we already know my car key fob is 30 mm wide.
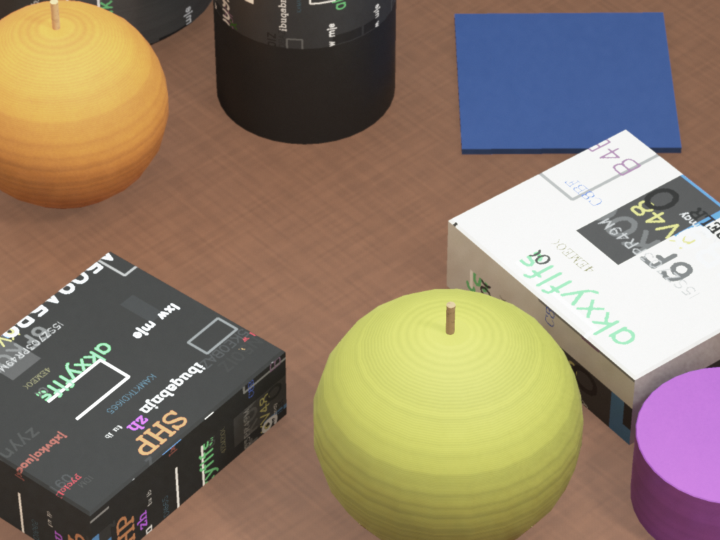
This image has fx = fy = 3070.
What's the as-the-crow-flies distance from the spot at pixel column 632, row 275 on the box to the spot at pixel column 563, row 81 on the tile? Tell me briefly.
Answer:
127 mm
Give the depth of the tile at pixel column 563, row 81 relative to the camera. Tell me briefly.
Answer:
1027 mm.
